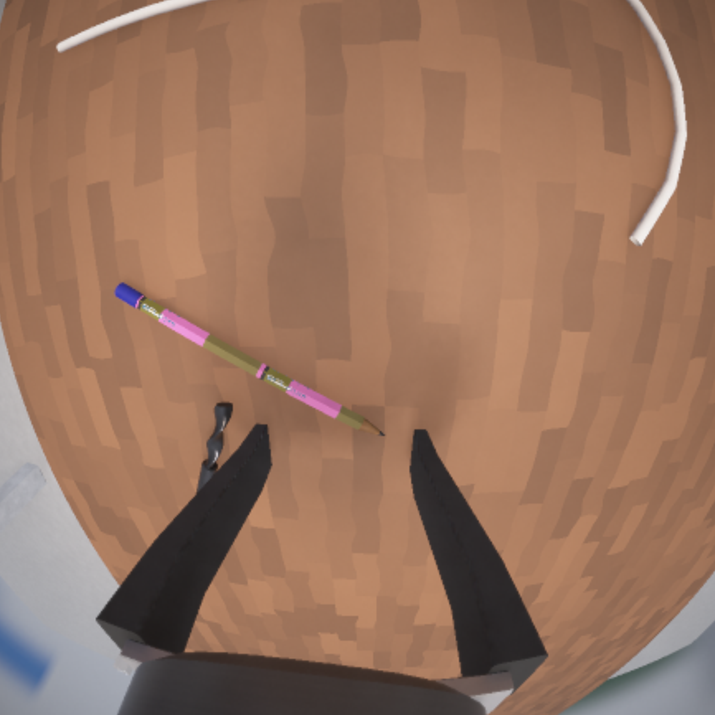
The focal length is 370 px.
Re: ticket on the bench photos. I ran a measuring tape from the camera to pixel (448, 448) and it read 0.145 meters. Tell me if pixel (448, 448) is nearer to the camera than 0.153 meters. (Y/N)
Y
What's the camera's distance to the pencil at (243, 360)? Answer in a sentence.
The depth of the pencil at (243, 360) is 0.129 meters.
